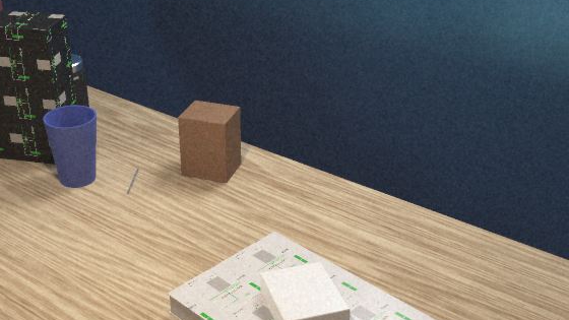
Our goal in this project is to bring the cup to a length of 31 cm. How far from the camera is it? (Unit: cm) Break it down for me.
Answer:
Real size ~ 11.4 cm
Opposite edges: (69, 106), (69, 187)
Size in pixels = 187 - 106 = 81 px
Focal length ~ 830 px
Depth = focal length * real size / size in pixels = 830 * 11.4 / 81 = 116.8 cm
